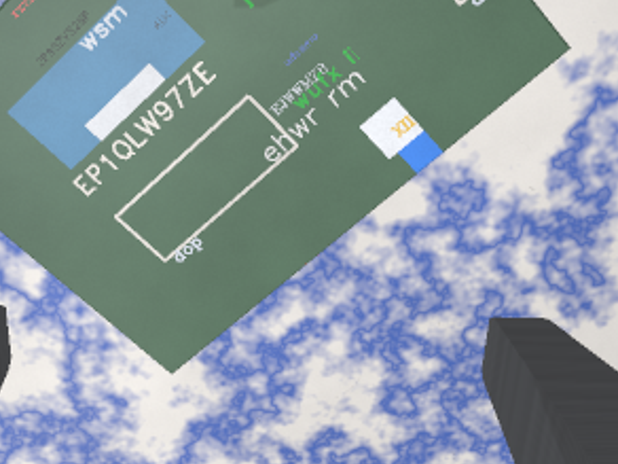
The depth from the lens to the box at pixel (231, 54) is 192 mm.
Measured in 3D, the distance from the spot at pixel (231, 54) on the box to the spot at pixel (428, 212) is 138 mm.
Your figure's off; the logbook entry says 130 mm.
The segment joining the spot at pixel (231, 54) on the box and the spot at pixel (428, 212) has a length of 130 mm.
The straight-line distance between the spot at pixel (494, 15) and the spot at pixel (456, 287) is 142 mm.
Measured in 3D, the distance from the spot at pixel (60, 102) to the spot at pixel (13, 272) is 121 mm.
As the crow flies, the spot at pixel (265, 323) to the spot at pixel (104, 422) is 84 mm.
